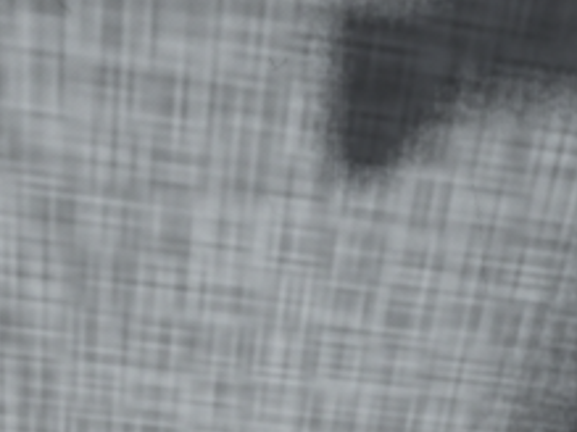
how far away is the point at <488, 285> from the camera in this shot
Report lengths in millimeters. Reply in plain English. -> The camera is 206 mm from the point at <488, 285>.
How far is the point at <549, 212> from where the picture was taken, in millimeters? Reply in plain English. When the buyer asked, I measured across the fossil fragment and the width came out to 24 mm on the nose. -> Depth: 200 mm.
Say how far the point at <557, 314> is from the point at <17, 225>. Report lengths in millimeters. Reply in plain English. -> Somewhere around 137 mm.
